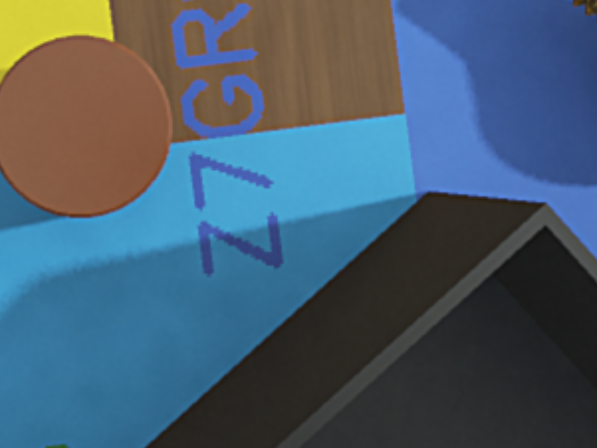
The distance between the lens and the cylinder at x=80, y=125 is 17.4 cm.
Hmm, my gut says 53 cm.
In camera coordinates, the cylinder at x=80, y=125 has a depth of 17.4 cm.
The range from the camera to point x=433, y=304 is 14.8 cm.
